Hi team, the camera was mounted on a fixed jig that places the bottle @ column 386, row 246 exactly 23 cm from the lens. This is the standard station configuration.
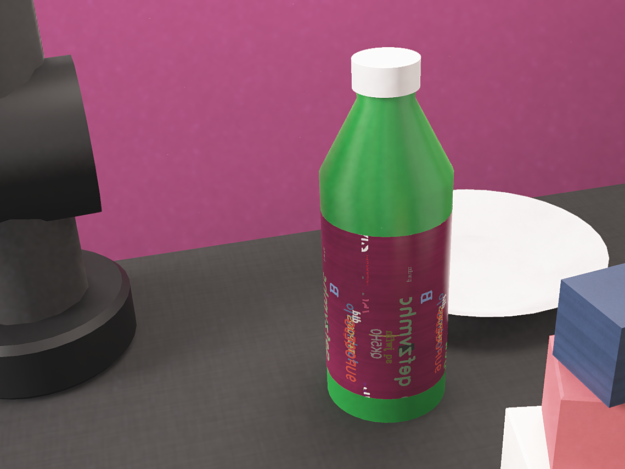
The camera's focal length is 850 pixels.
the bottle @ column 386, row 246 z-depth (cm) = 23
